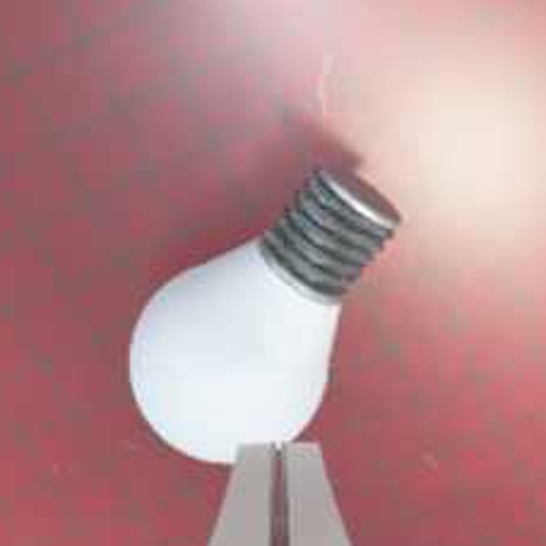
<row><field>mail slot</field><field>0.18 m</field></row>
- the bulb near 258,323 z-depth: 0.19 m
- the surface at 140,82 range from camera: 0.21 m
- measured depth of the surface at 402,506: 0.26 m
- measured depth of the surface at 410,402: 0.25 m
